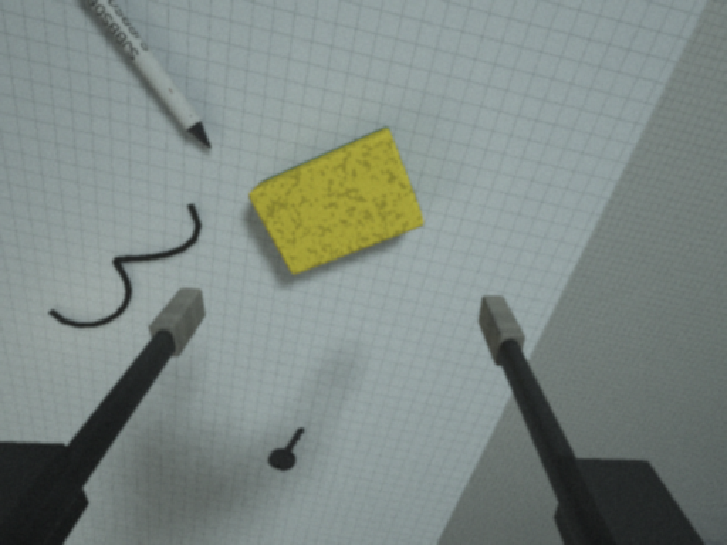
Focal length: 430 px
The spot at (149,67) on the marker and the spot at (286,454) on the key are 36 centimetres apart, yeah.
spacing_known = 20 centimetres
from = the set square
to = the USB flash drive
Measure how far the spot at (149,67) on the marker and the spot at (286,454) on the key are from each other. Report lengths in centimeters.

36 centimetres

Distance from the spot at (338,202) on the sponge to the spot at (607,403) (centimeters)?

188.4 centimetres

